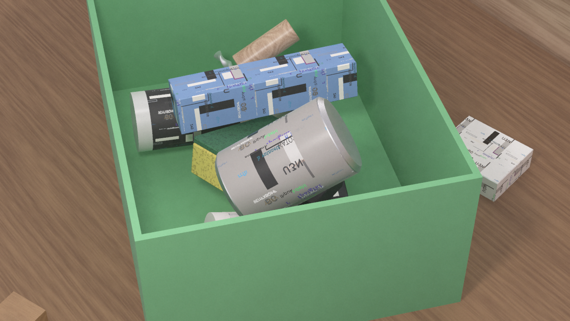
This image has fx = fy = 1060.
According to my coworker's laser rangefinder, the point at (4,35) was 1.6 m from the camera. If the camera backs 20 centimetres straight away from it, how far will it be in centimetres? 180
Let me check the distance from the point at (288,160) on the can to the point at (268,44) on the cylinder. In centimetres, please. 31.5
